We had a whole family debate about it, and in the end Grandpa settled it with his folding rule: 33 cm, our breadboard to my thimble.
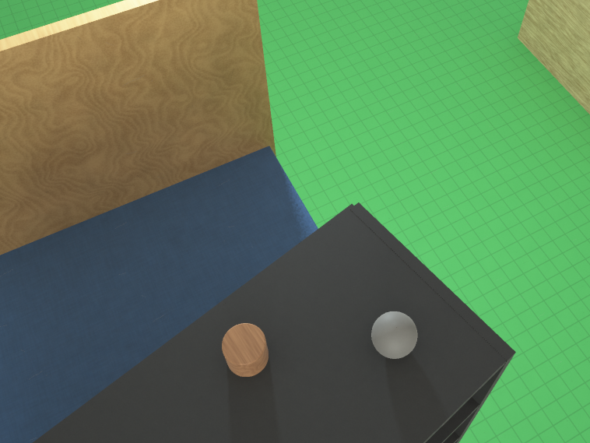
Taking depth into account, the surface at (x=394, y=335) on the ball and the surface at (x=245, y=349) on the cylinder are 12 cm apart.
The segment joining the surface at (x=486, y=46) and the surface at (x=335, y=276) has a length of 210 cm.
